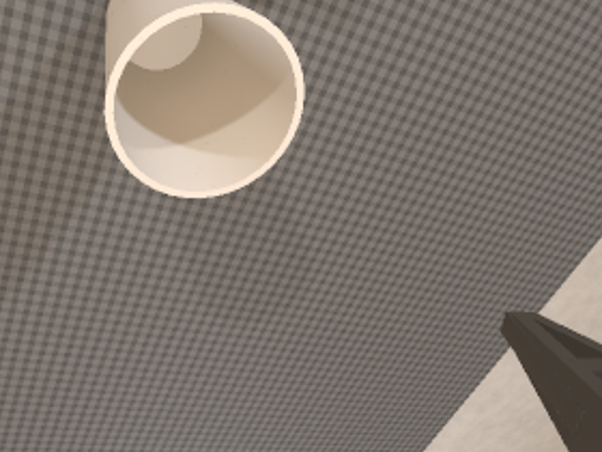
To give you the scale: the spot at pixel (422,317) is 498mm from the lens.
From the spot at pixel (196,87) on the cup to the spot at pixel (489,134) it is 217mm.
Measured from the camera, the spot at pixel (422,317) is 498mm away.
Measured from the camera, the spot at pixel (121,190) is 331mm away.
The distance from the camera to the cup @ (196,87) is 280mm.
